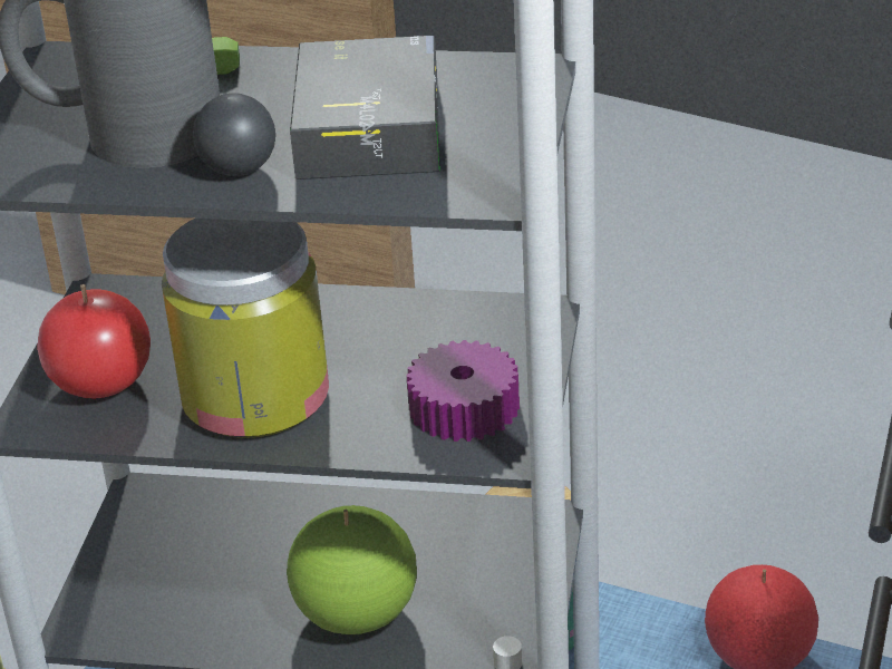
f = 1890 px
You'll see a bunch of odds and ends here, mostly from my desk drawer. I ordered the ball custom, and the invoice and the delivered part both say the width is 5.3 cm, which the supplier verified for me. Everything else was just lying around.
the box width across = 9.6 cm
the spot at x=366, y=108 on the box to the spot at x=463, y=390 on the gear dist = 22.7 cm
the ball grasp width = 5.3 cm
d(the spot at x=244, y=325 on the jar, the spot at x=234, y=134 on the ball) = 14.9 cm
